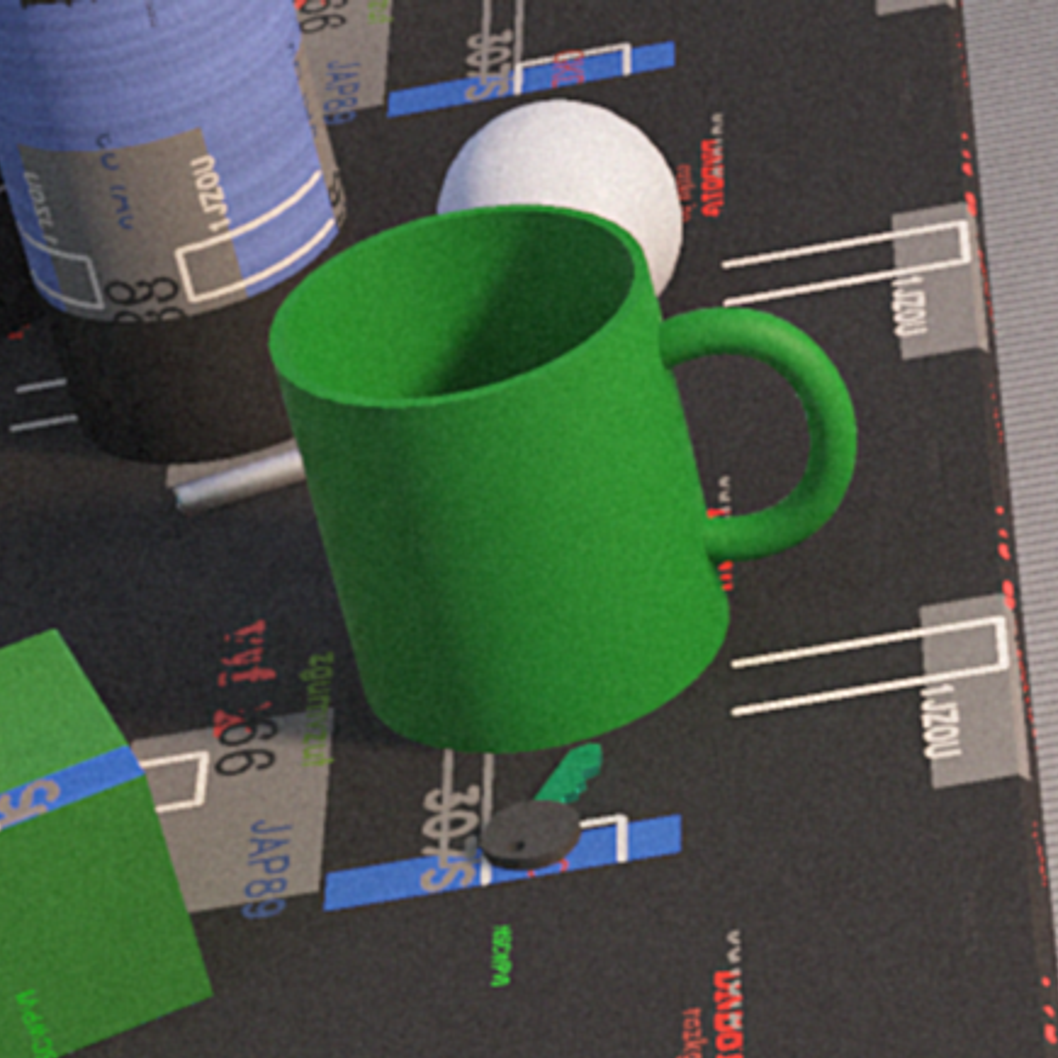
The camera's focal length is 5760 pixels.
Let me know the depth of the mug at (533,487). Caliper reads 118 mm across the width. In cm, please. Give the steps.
Actual size = 11.8 cm (from the question)
Edges: (322, 529), (842, 384)
Size in pixels = √((842 − 322)² + (529 − 384)²) = 540 px
Depth = focal length × actual size ÷ size in pixels = 5760 × 11.8 ÷ 540 = 125.9 cm
